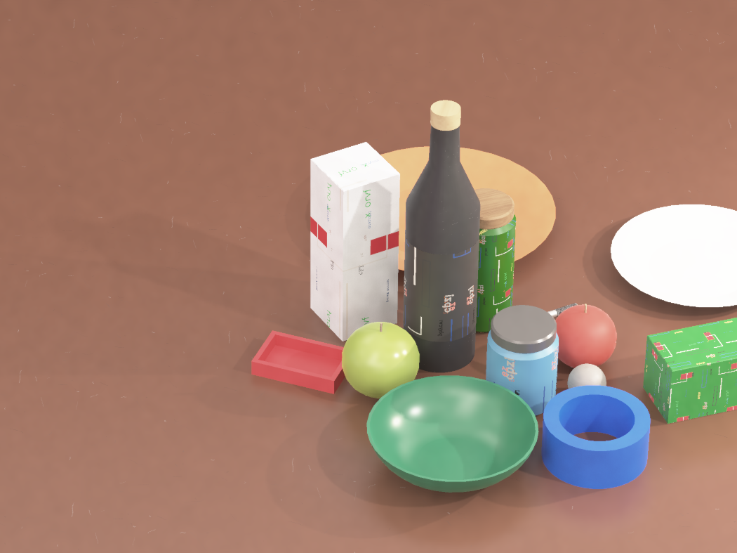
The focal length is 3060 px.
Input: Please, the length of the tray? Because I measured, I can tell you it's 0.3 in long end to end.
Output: Roughly 0.3 feet. The 0.3 in figure must have the wrong number or unit.
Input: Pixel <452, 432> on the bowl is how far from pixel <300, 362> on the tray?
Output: Approximately 0.6 feet.
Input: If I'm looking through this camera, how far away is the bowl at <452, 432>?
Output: That's 10.2 feet.
